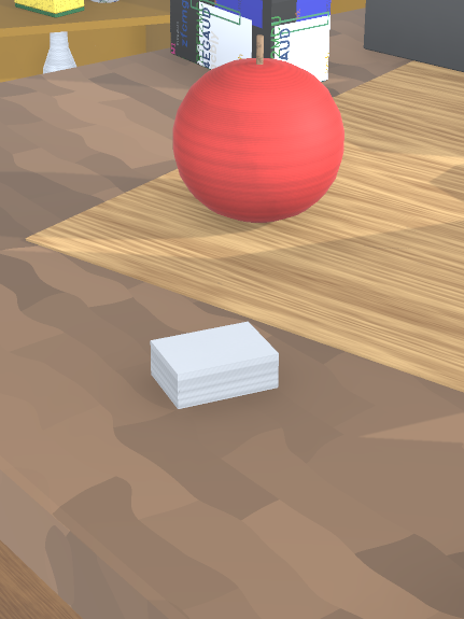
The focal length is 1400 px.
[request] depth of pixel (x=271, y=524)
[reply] About 0.351 meters
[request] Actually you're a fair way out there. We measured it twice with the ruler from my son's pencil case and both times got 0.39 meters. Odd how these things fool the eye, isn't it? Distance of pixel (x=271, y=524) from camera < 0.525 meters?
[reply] Yes
